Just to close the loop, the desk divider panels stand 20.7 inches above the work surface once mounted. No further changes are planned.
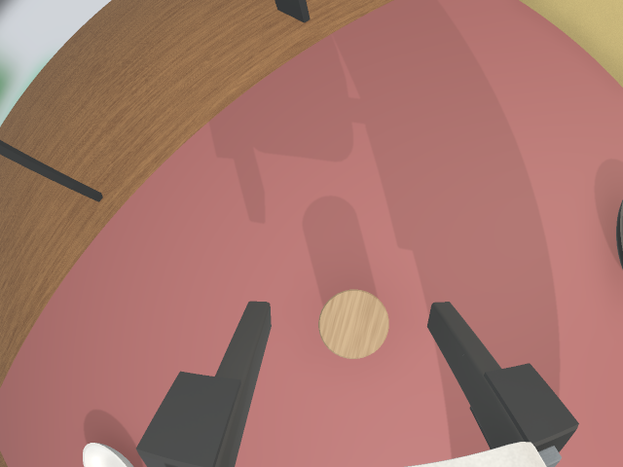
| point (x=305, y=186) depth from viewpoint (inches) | 8 |
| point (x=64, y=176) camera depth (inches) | 44.2 |
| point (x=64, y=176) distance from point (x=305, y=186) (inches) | 62.3 |
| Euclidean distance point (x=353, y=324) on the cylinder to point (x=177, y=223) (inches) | 6.1 |
